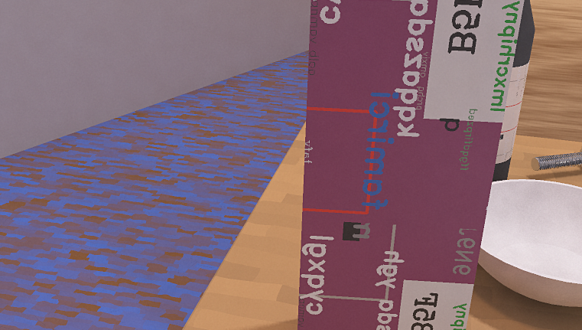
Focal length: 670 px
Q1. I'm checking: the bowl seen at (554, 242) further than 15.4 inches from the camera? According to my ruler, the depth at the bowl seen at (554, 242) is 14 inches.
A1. No.

